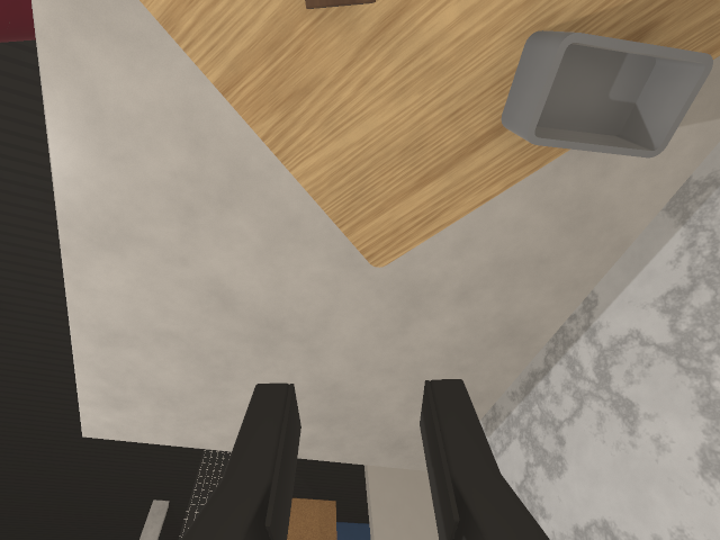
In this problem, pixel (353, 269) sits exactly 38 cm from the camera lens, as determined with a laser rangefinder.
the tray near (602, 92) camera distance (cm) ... 29.6
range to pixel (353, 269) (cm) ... 38
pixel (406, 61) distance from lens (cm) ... 27.5
